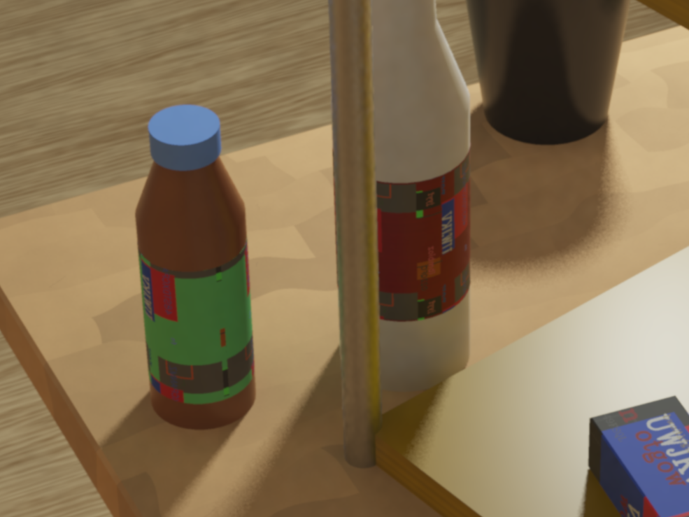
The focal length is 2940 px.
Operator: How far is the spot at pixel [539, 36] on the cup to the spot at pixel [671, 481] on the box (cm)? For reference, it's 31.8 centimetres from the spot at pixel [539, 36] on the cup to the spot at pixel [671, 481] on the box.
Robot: 31.8 centimetres
